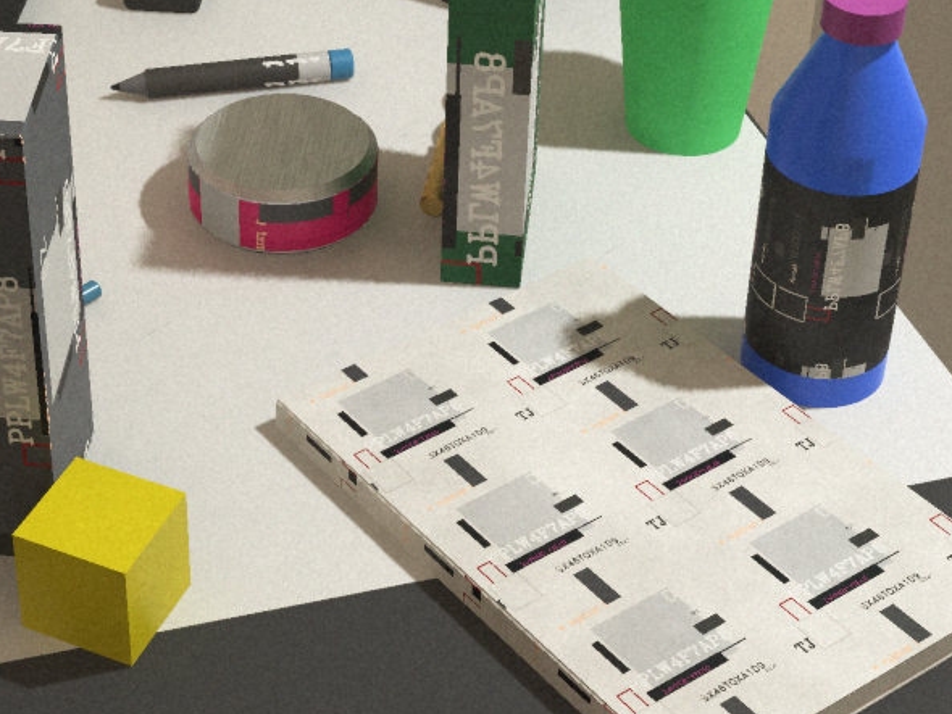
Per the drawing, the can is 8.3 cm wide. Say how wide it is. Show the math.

Actual span ≈ 8.3 cm (as stated)
So the width is 8.3 cm.
